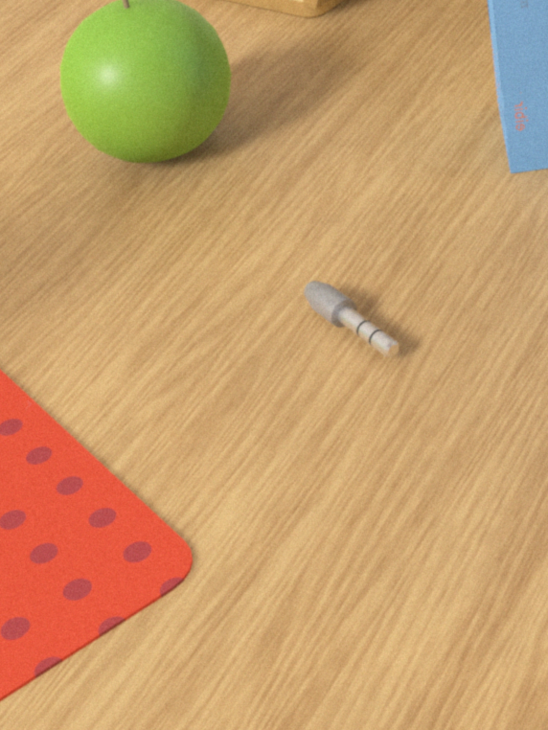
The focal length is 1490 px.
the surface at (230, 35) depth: 73.6 centimetres
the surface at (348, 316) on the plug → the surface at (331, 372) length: 2.2 centimetres
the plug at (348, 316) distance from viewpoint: 52 centimetres
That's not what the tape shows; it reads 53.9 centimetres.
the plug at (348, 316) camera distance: 53.9 centimetres
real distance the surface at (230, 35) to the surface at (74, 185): 14.5 centimetres
